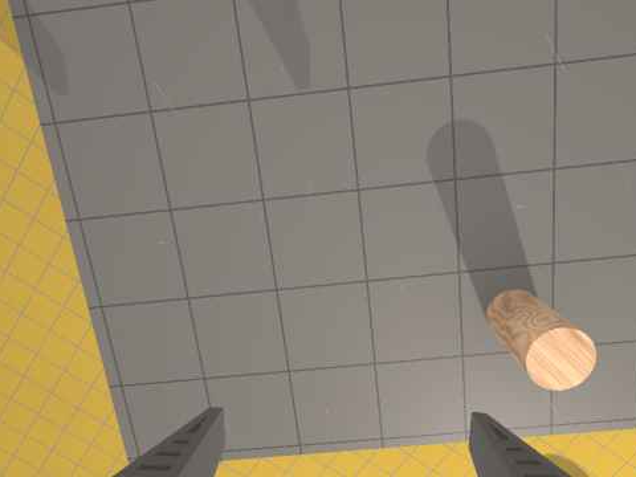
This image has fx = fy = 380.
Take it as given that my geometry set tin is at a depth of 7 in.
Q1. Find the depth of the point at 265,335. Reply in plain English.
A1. 7.4 in from the camera.

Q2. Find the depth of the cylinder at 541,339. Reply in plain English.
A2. 5.3 in, roughly.

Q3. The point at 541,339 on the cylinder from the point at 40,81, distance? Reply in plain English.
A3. It's about 9 in.

